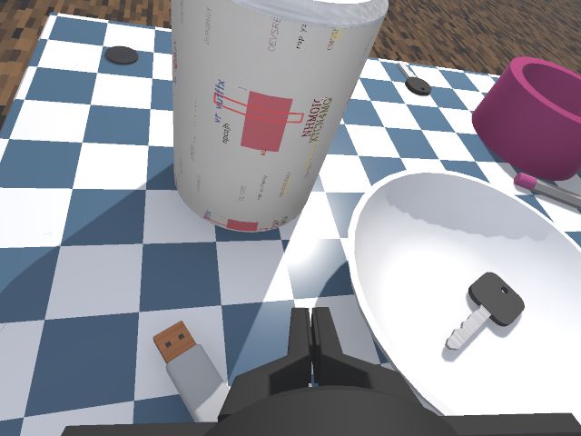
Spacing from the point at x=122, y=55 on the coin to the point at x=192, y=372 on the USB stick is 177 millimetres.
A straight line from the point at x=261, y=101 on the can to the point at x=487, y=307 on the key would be 120 millimetres long.
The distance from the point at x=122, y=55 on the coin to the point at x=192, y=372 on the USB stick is 177 millimetres.
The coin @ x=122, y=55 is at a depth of 199 millimetres.
